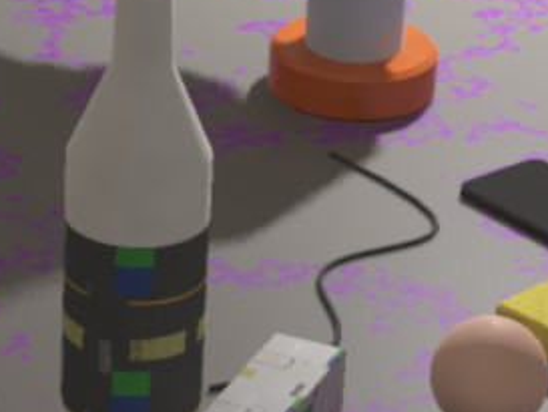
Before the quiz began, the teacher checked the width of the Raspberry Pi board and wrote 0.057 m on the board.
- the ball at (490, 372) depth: 1.8 m
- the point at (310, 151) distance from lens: 2.1 m
